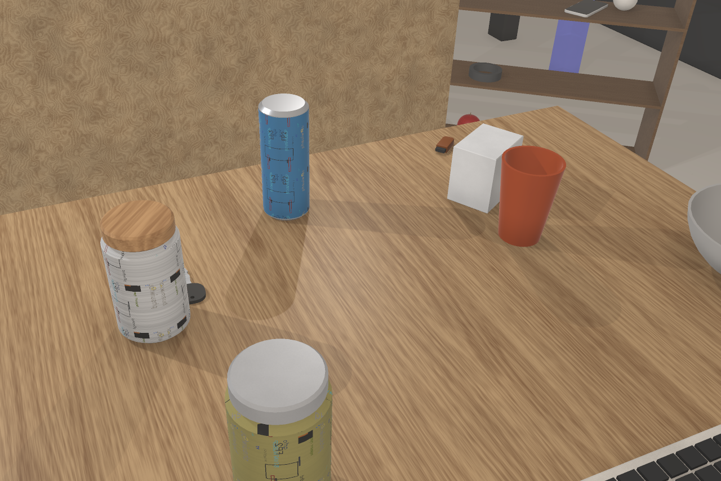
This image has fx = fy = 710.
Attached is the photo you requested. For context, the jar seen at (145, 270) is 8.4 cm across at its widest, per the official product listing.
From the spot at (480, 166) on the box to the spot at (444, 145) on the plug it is 20.4 cm.
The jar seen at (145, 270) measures 8.4 cm across.
